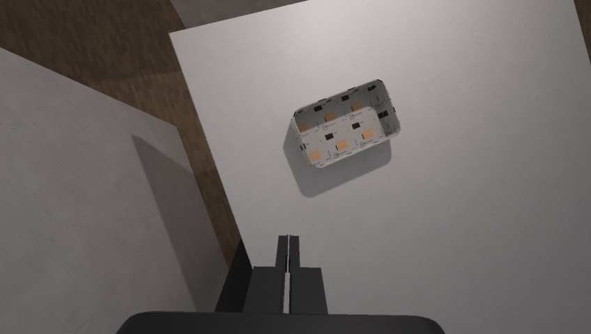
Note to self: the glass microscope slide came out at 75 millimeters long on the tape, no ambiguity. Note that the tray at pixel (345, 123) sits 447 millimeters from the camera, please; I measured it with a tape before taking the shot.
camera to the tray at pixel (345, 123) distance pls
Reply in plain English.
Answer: From what you told me, 447 millimeters.
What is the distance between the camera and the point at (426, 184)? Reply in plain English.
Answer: 477 millimeters.
